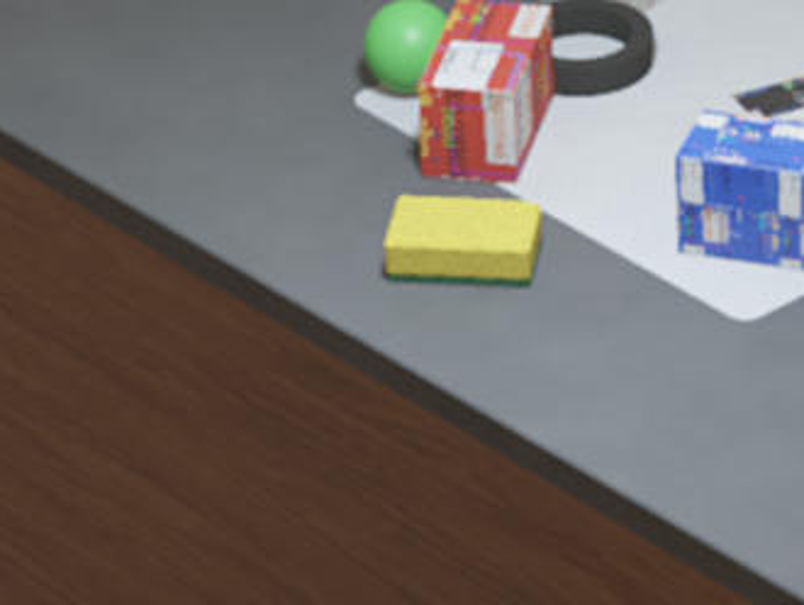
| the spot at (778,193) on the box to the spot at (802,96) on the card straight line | 24 cm |
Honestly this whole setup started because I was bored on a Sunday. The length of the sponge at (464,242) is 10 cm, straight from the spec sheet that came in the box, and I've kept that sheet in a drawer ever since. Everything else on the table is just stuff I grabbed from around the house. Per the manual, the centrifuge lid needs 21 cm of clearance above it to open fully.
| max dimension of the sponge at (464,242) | 10 cm |
